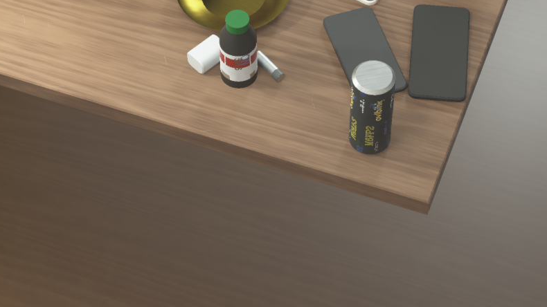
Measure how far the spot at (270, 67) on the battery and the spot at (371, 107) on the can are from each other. about 0.2 meters
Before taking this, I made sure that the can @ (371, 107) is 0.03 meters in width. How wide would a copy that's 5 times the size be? 0.15 meters
